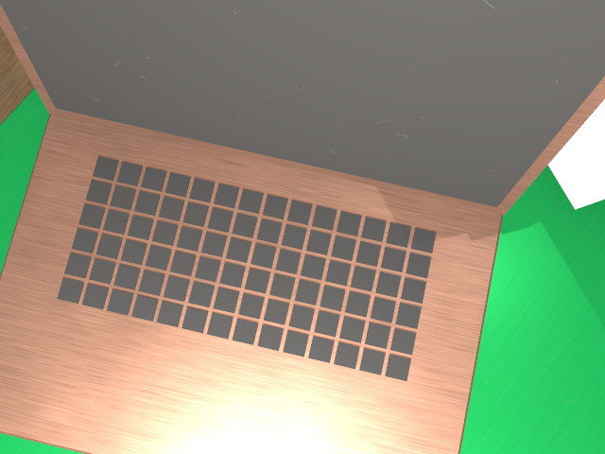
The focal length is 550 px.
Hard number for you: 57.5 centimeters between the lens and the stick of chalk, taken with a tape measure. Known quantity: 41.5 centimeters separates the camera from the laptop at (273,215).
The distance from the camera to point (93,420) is 39.5 centimeters.
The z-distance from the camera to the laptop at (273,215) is 41.5 centimeters.
